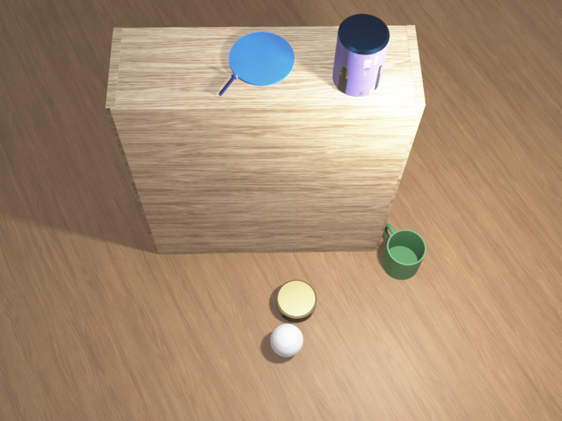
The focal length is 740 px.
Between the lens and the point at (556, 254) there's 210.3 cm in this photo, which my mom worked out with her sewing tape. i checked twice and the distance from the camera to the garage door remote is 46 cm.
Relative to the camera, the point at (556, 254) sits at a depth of 210.3 cm.
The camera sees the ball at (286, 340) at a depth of 189.3 cm.
